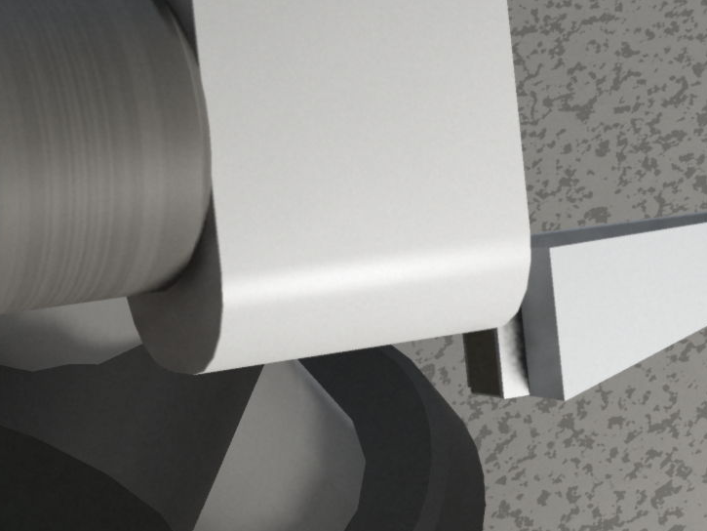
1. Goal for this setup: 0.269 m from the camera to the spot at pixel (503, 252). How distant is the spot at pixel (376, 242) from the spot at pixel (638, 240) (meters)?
0.056 m
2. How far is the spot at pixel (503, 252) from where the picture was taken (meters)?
0.54 m from the camera.
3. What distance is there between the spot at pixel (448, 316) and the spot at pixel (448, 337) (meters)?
0.477 m
